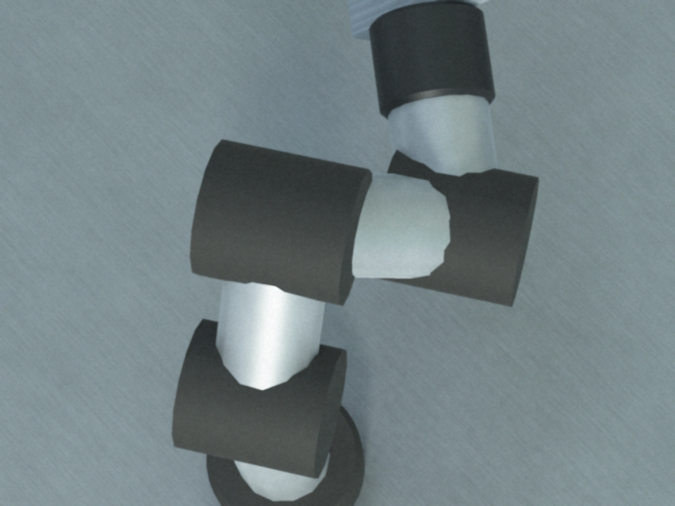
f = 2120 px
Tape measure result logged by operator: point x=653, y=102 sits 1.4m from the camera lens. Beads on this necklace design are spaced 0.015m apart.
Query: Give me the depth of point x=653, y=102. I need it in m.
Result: 1.4m.
